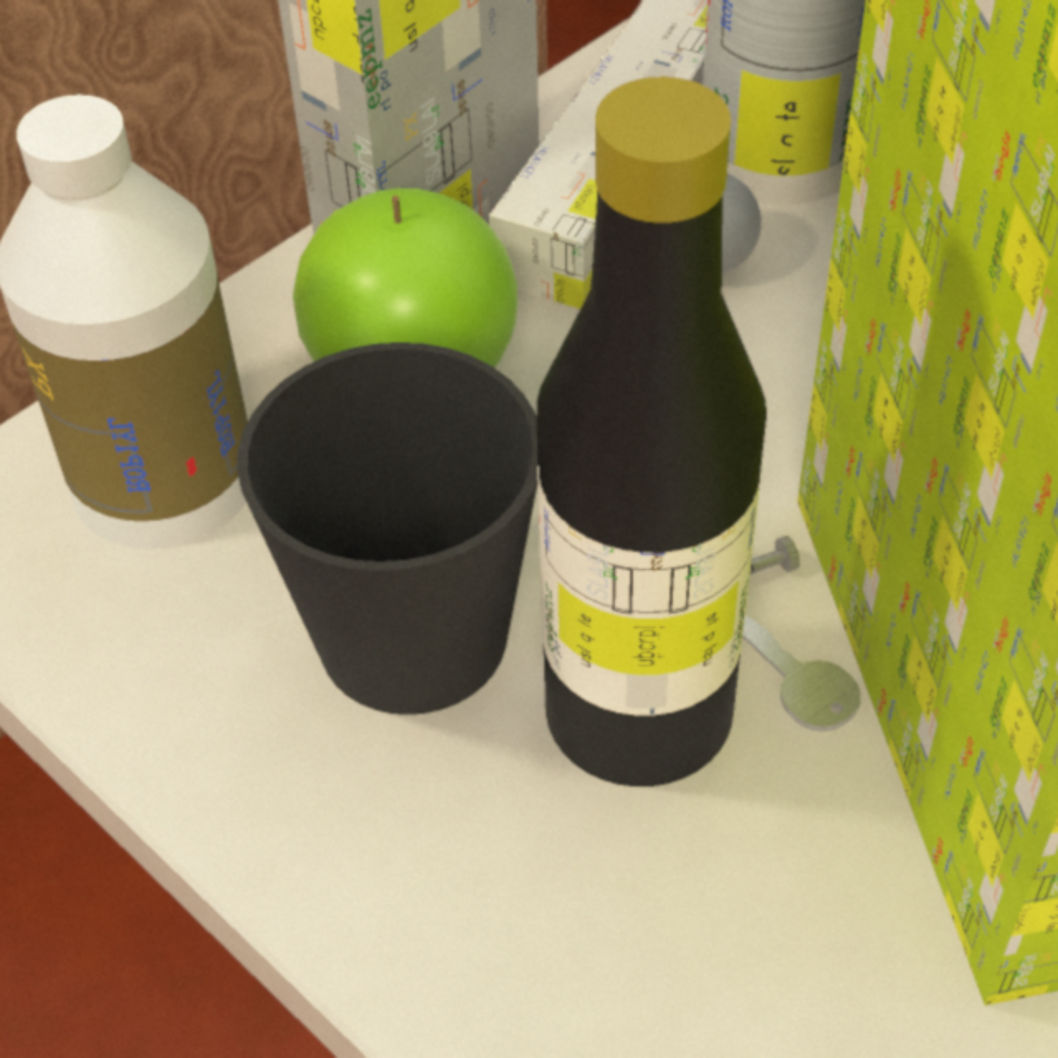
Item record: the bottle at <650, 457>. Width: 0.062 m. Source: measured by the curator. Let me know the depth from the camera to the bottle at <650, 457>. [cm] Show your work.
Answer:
Actual span = 6.2 cm, as given
Edge pixels: (538, 431), (764, 431)
Apparent span = 764 - 538 = 226 px
Focal length ≈ 1840 px
Distance from the camera = focal length * actual span / apparent span = 1840 * 6.2 / 226 = 50.5 cm
